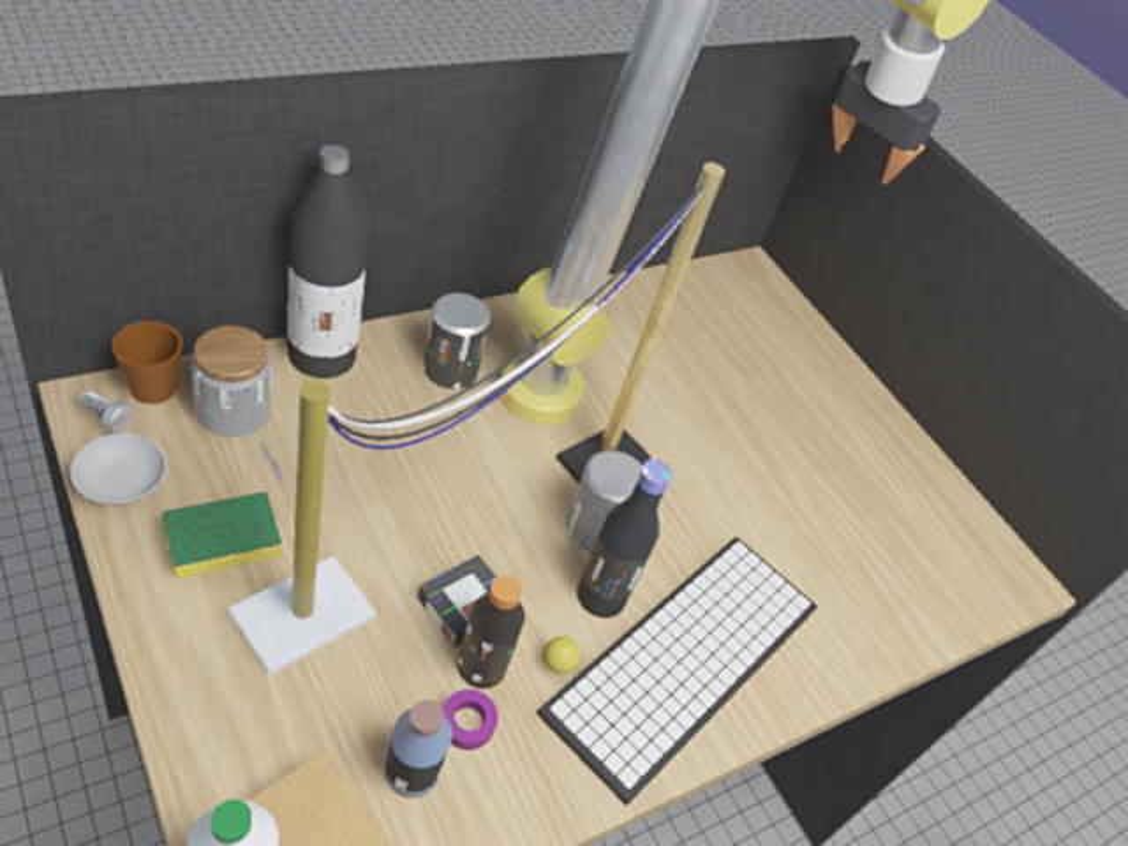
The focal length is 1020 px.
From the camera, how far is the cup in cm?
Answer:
about 123 cm
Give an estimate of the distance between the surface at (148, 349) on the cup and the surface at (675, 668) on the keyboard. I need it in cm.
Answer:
about 72.5 cm
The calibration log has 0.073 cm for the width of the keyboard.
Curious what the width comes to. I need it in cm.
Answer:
It looks closer to 12.7 cm, so I'd double-check that 0.073 cm.
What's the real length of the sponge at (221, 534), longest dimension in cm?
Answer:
about 11.2 cm
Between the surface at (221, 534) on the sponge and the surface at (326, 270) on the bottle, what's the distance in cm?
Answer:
about 32.1 cm
